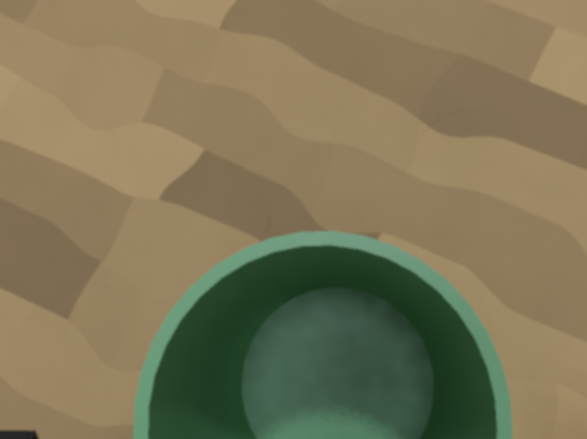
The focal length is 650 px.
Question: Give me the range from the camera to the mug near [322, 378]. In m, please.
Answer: around 0.236 metres

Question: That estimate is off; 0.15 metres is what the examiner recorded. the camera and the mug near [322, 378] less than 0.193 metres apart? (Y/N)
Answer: Y

